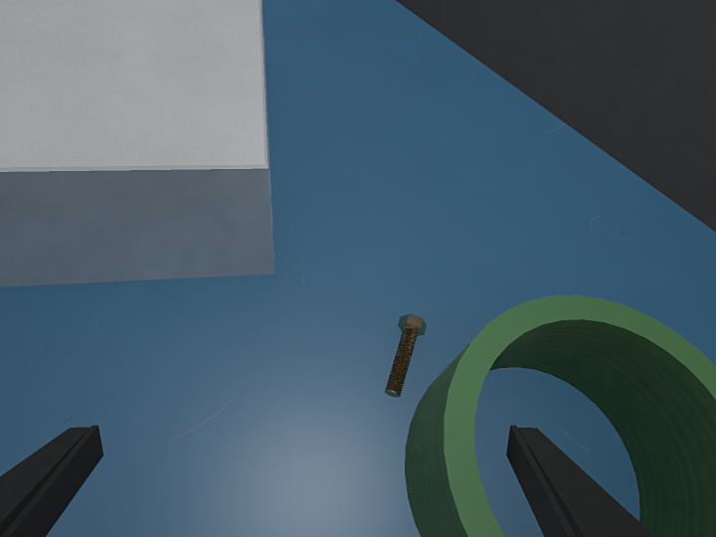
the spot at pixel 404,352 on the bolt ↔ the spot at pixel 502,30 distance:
600 millimetres
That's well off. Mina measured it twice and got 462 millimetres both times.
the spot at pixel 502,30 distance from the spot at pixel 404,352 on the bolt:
462 millimetres
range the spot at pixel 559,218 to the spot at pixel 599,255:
19 millimetres
